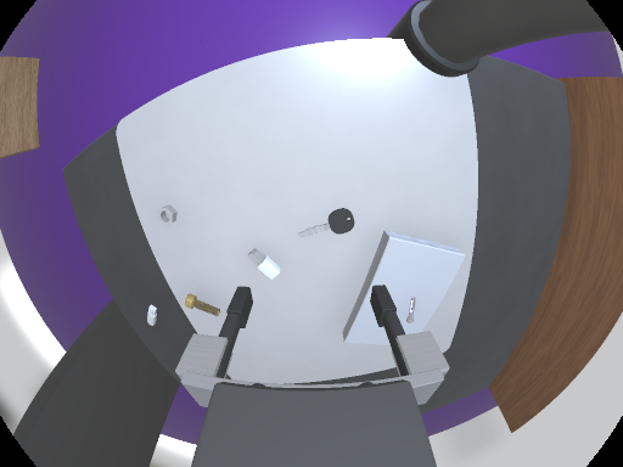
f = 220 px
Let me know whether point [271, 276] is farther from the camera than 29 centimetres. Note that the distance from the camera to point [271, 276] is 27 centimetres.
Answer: No.
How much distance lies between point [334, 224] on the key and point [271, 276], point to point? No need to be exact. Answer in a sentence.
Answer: Point [334, 224] on the key and point [271, 276] are 10 centimetres apart.
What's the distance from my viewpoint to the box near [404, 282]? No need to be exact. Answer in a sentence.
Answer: Seen from the camera, the box near [404, 282] lies at a depth of 27 centimetres.
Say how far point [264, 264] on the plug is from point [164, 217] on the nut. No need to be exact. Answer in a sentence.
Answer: In the real scene, point [264, 264] on the plug and point [164, 217] on the nut are separated by 15 centimetres, point to point.
